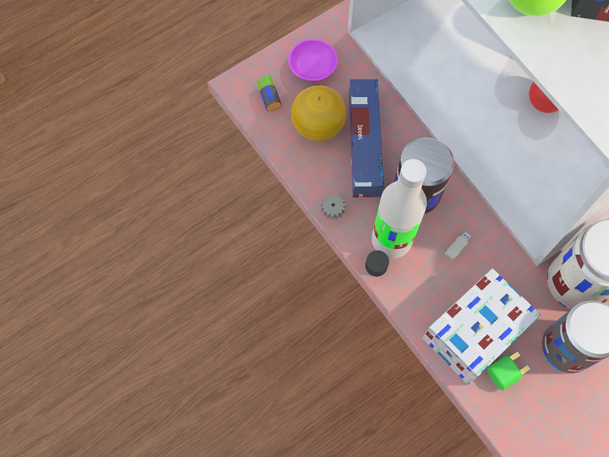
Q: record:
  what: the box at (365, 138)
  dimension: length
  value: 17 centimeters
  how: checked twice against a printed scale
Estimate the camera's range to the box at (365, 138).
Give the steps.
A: Real size = 17.0 cm (from the question)
Edges: (363, 79), (368, 197)
Apparent size = sqrt((368 - 363)^2 + (197 - 79)^2) = 118 px
Focal length: about 750 px
Distance = focal length * real size / apparent size = 750 * 17.0 / 118 = 108.1 cm
